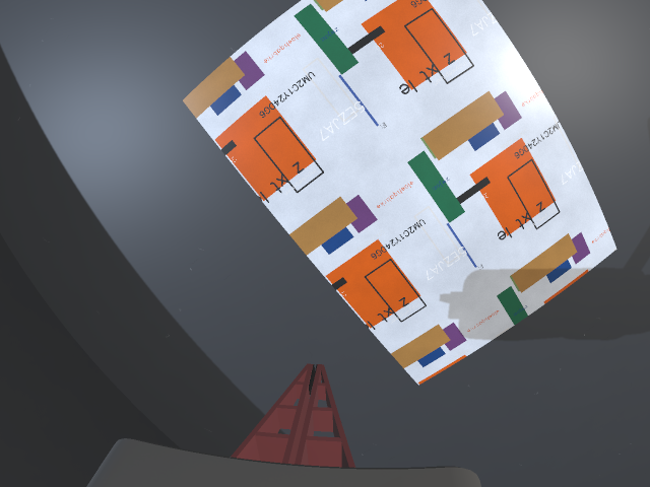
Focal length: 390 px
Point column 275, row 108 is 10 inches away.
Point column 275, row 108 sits 10 inches from the camera.
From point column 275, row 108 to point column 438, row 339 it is 9 inches.
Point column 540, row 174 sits 10 inches from the camera.
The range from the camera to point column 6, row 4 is 9 inches.
